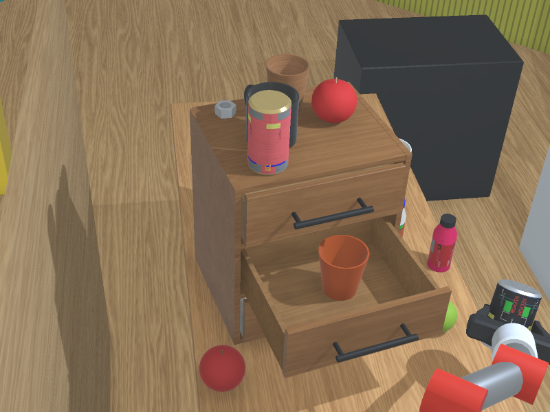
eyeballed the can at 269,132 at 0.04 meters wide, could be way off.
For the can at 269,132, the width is 0.06 meters.
